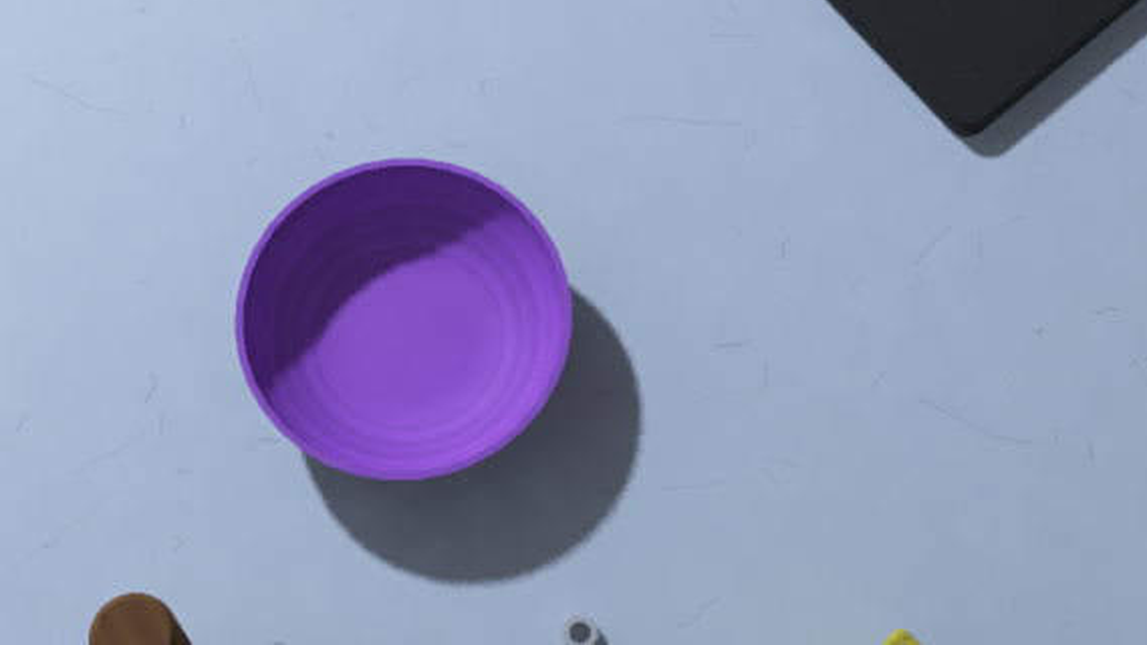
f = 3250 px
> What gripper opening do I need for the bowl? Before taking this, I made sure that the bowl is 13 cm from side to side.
13 cm
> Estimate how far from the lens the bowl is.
129 cm
